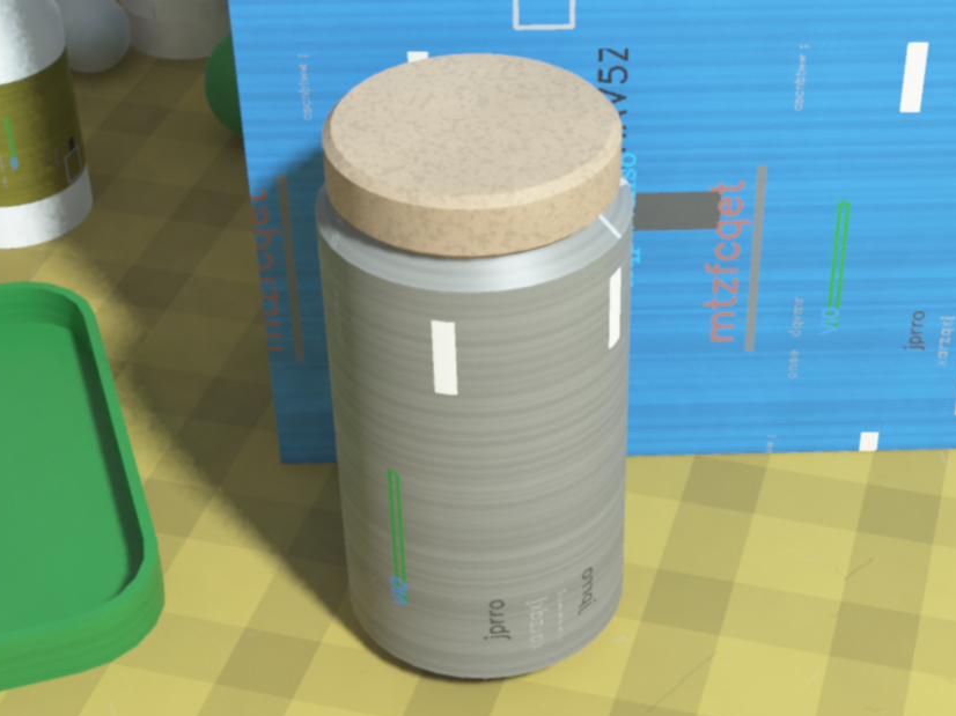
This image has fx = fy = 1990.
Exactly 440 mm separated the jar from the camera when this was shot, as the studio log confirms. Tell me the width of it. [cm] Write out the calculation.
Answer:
Depth ~ 44.0 cm (given)
Edge pixels: (329, 365), (627, 365)
Span in pixels = 627 - 329 = 298 px
True span = depth * span in pixels / focal length = 44.0 * 298 / 1990 = 6.6 cm
